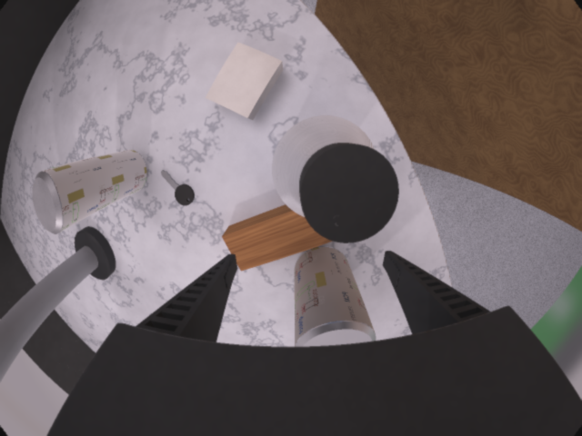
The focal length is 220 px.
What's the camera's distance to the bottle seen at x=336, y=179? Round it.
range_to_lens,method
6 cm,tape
6 cm
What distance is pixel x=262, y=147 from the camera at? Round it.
21 cm
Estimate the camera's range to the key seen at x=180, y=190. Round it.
23 cm
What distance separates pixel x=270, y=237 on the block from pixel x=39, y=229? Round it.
52 cm
